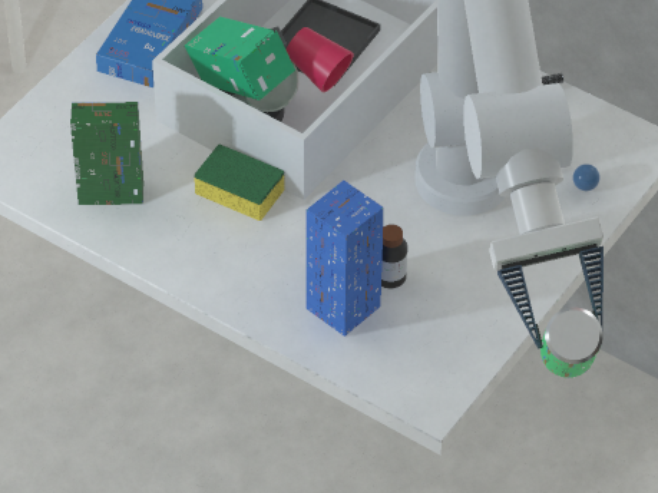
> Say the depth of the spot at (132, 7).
382 centimetres
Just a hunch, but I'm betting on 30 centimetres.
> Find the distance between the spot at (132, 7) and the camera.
382 centimetres
